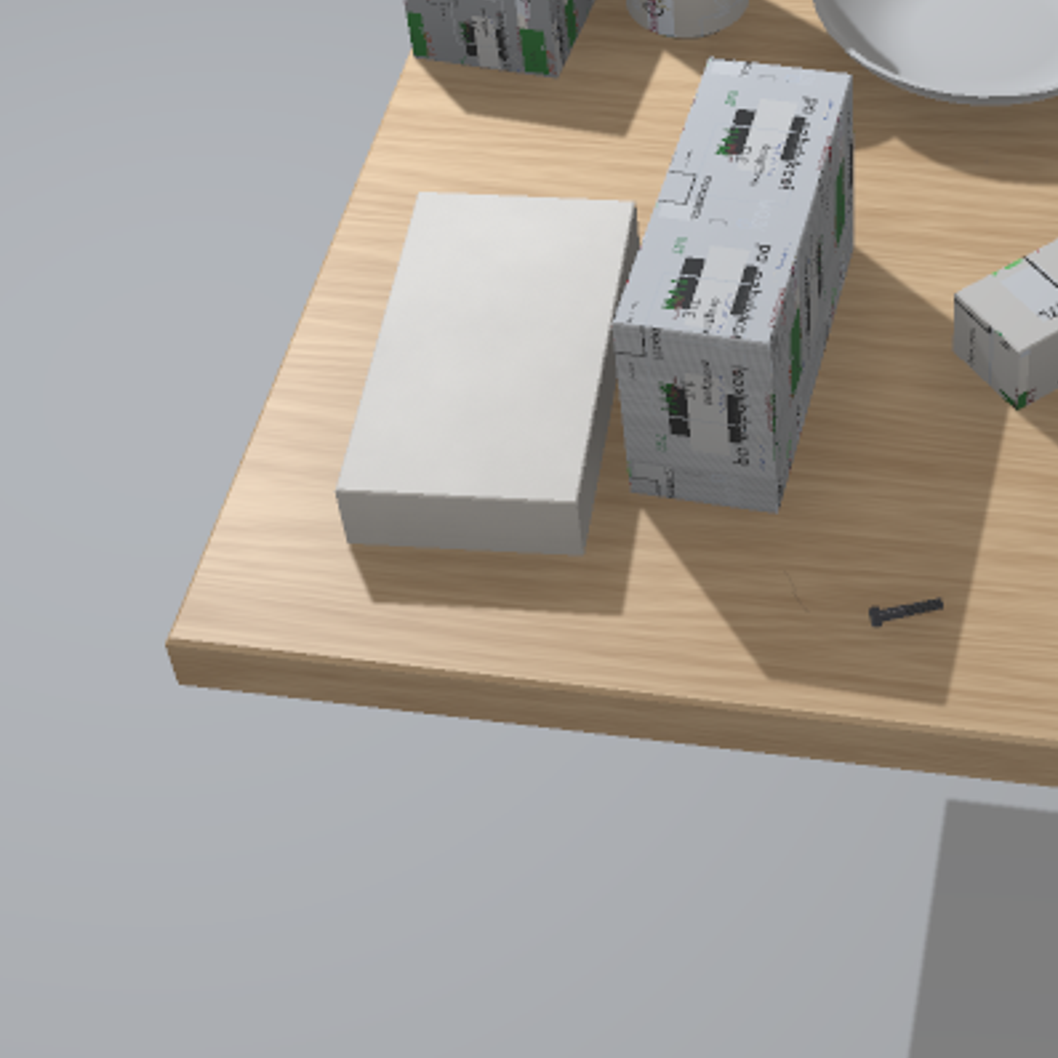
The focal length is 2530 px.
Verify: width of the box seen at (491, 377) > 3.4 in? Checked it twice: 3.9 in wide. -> Yes.
